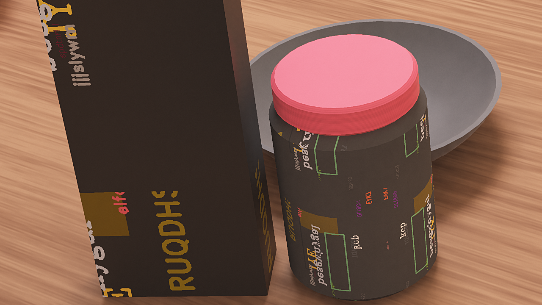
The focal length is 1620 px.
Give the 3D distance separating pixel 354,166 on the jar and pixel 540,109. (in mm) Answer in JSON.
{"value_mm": 207}
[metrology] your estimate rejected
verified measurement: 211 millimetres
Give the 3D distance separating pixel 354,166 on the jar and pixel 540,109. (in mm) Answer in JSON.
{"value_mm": 211}
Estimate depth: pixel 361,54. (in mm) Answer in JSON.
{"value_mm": 769}
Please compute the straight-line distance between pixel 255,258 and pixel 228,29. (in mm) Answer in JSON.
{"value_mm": 128}
